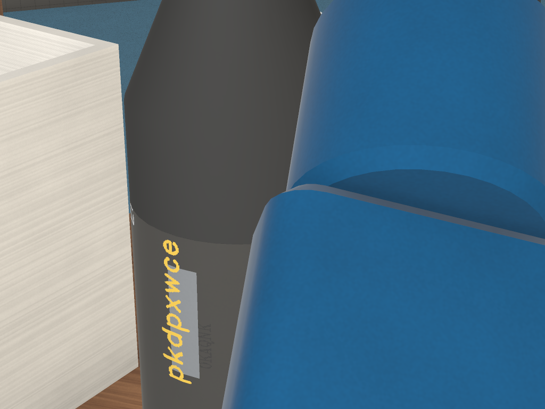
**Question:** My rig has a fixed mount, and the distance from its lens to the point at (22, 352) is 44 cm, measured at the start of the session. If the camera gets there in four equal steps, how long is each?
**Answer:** 11 cm

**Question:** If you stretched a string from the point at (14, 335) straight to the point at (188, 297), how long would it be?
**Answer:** 14 cm

